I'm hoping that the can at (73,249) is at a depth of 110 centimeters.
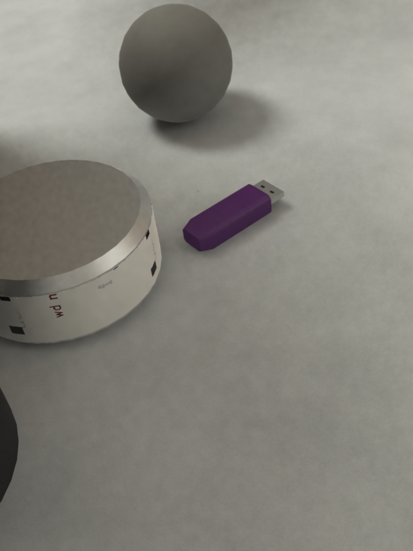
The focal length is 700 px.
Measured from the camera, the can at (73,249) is 27 centimeters away.
